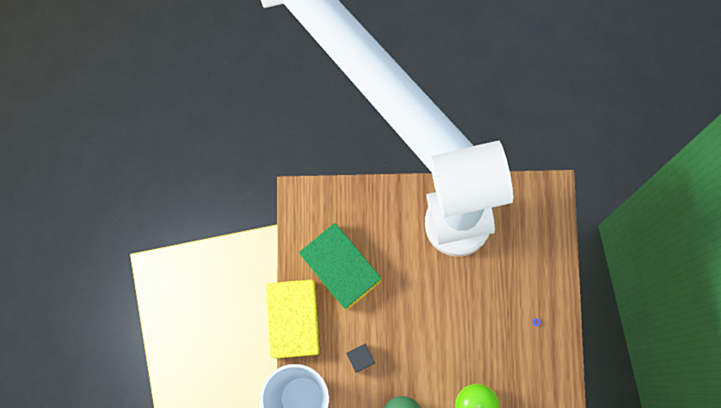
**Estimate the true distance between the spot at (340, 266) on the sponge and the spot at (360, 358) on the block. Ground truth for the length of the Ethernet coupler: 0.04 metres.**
Approx. 0.13 metres

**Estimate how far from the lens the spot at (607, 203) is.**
Approx. 2.39 metres

